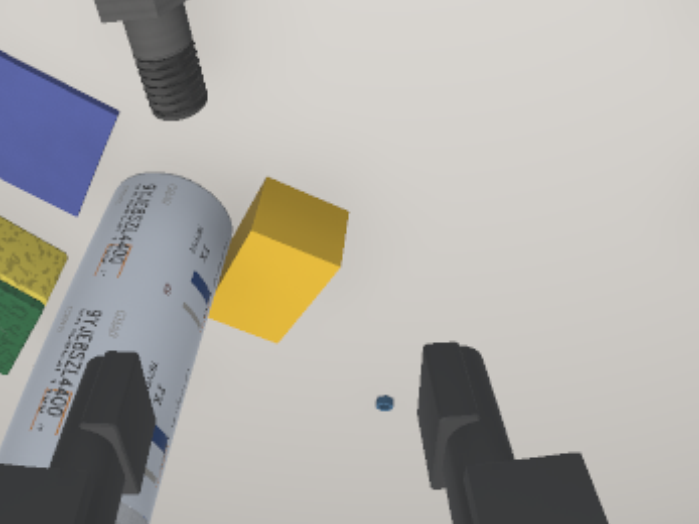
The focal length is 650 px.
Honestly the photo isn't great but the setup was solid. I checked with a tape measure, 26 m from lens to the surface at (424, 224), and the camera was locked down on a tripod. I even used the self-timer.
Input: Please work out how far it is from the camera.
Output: I think there's been a mix-up: it looks like 26 cm, not 26 m.
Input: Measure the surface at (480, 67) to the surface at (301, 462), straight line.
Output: roughly 34 cm
